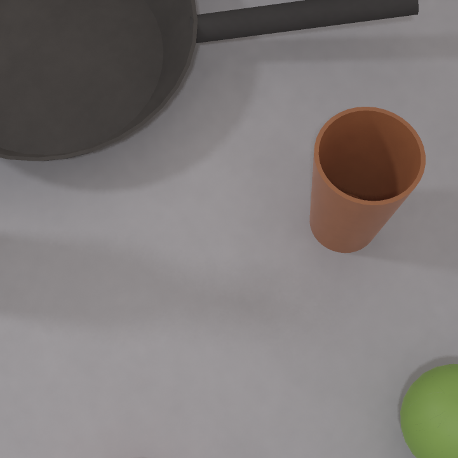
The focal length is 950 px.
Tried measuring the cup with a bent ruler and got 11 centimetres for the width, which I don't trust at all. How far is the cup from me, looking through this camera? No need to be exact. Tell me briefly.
The cup sits about 69 centimetres away.
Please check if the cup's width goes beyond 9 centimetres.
no
